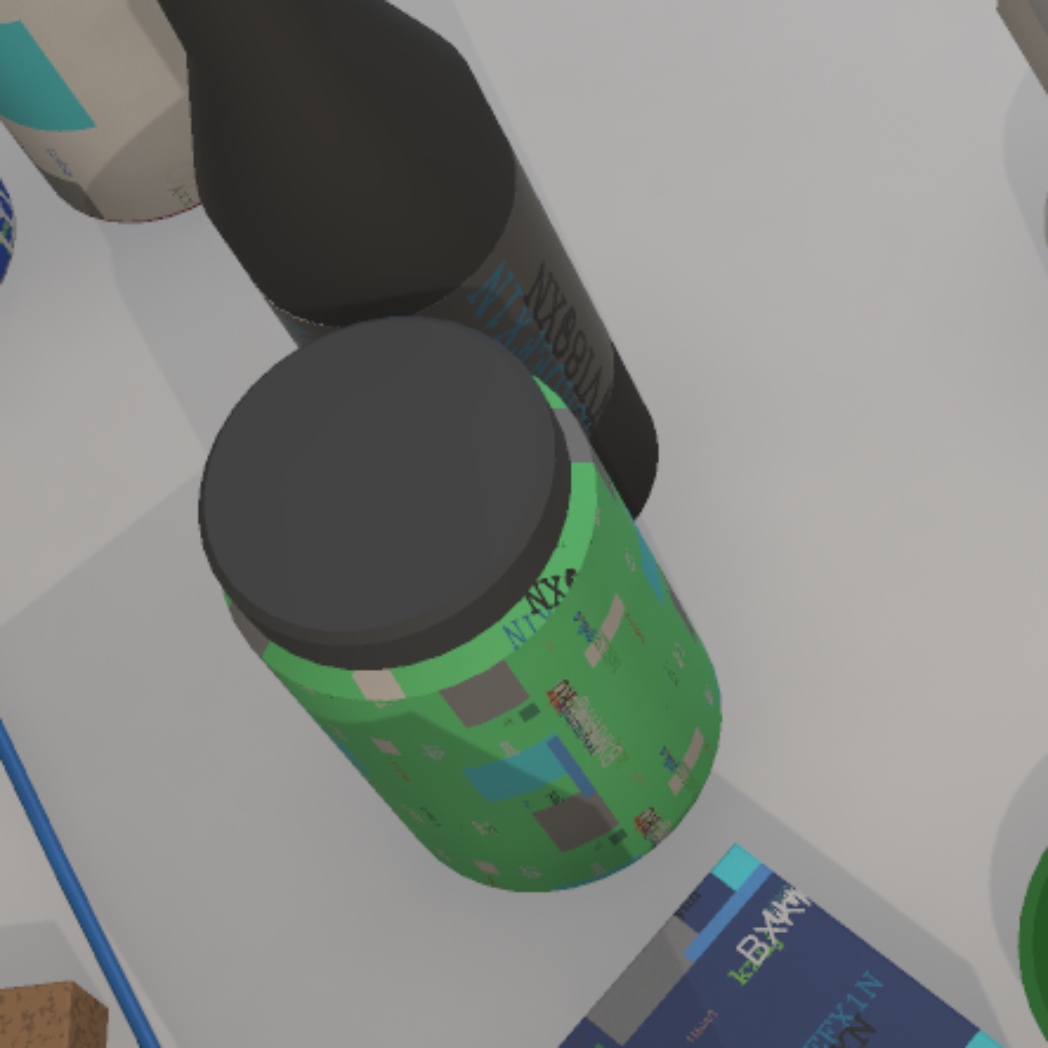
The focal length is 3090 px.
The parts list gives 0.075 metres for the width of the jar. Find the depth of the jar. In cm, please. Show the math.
Actual span = 7.5 cm (given)
Endpoints: (324, 728), (611, 479)
Span in the image = sqrt((611 - 324)^2 + (728 - 479)^2) = 380 px
Depth = focal length * actual span / span in the image = 3090 * 7.5 / 380 = 61.0 cm
